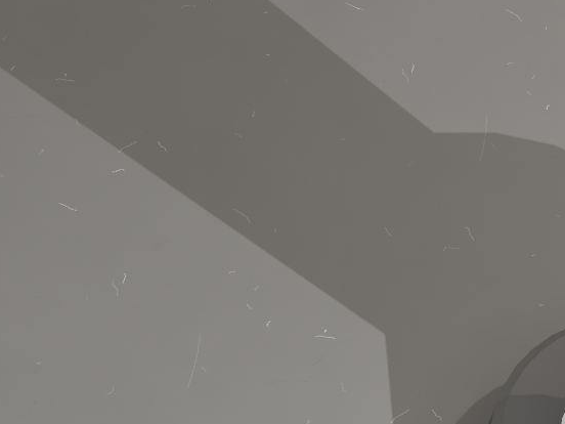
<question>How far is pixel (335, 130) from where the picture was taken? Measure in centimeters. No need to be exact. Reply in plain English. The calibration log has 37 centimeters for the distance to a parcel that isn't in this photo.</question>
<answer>The z-distance from the camera to pixel (335, 130) is 84 centimeters.</answer>
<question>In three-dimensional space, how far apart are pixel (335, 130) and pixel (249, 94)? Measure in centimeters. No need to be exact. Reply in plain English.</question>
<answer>The straight-line distance between pixel (335, 130) and pixel (249, 94) is 4 centimeters.</answer>
